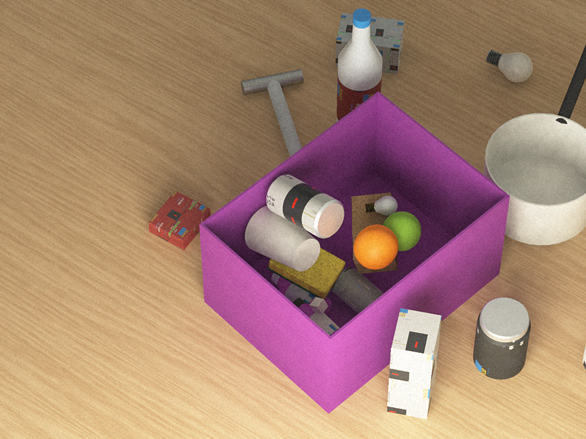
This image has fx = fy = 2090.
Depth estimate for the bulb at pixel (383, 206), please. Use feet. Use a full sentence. The bulb at pixel (383, 206) has a depth from the camera of 11.2 ft.
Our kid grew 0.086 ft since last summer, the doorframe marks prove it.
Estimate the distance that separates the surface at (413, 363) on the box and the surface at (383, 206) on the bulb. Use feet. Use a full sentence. The segment joining the surface at (413, 363) on the box and the surface at (383, 206) on the bulb has a length of 1 ft.
